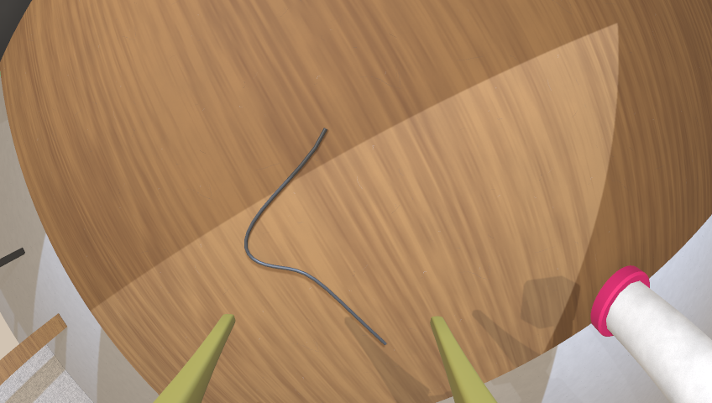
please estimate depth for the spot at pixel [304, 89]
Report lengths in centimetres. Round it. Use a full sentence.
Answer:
The spot at pixel [304, 89] has a depth from the camera of 22 cm.
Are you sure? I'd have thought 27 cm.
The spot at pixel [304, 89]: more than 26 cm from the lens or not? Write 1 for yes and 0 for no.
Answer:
0
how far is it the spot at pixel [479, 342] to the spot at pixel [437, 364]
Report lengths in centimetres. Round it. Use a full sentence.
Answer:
A string stretched from the spot at pixel [479, 342] to the spot at pixel [437, 364] would measure 5 cm.
